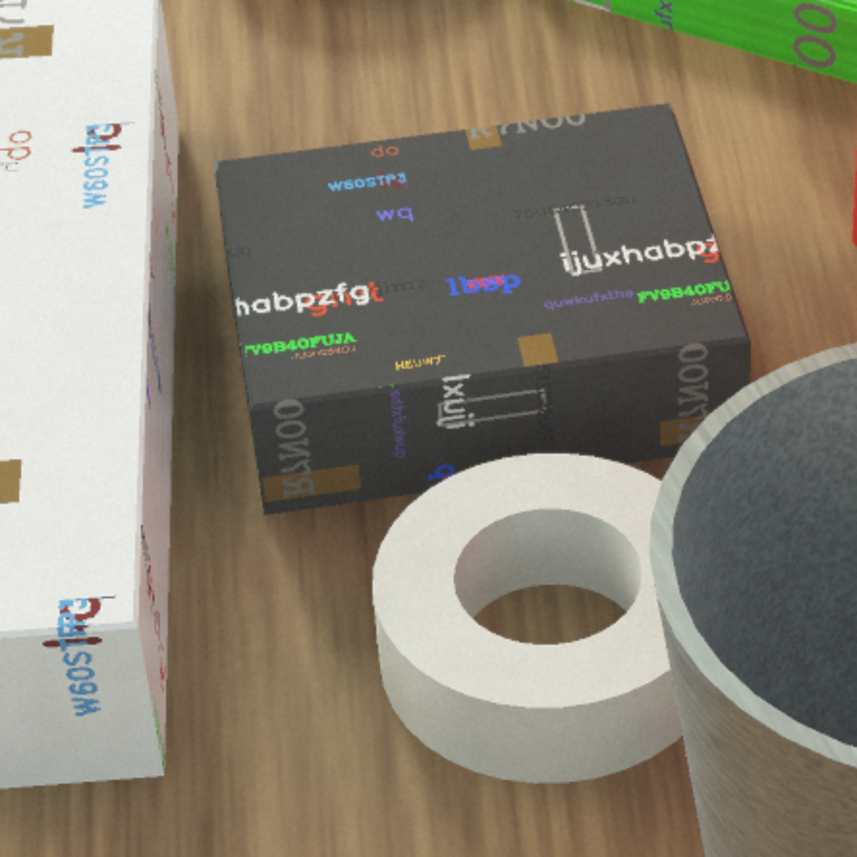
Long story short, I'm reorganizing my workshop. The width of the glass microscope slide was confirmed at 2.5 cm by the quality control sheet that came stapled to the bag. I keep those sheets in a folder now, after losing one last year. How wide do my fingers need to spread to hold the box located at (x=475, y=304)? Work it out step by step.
Depth ≈ 55.6 cm
Endpoints: (237, 338), (725, 269)
Size in pixels = √((725 - 237)² + (338 - 269)²) = 493 px
Focal length ≈ 3050 px
True size = depth · size in pixels / focal length = 55.6 · 493 / 3050 = 9.0 cm
